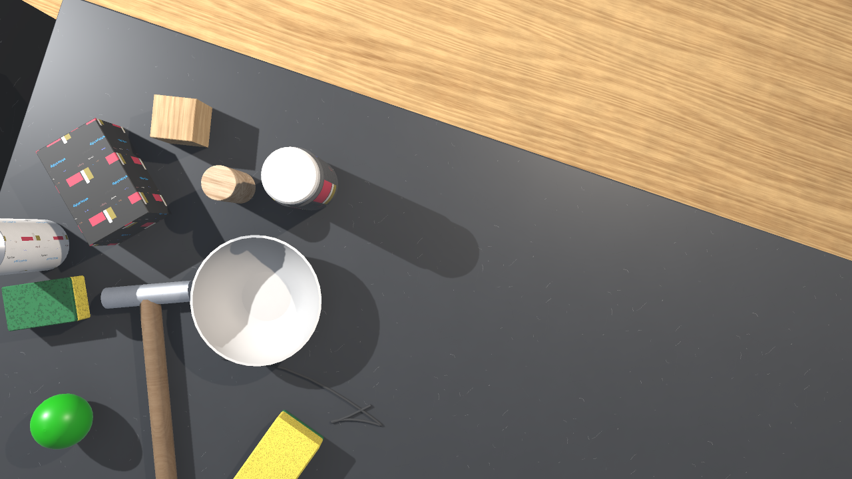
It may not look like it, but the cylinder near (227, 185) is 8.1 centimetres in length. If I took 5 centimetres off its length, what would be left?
That comes to 3.1 centimetres.
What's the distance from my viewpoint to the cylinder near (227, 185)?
79 centimetres from the camera.
